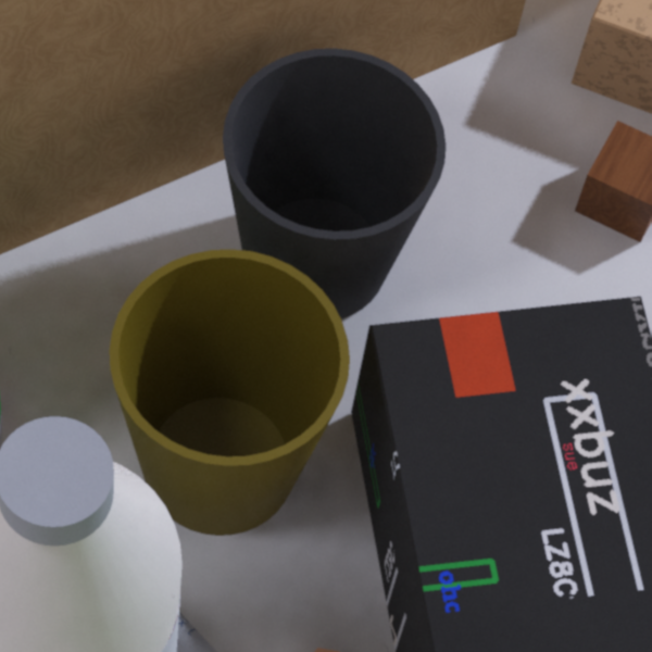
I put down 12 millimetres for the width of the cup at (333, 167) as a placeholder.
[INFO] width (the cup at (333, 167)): 73 millimetres.
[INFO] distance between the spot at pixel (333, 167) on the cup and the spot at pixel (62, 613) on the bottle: 282 millimetres.
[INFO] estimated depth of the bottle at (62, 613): 609 millimetres.
